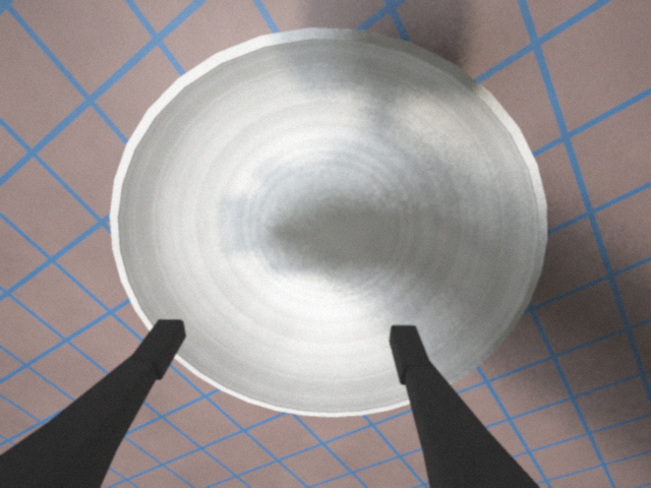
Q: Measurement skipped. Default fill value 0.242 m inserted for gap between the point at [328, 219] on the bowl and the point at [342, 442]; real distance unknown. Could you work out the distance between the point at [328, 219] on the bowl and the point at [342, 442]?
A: About 0.203 m apart.
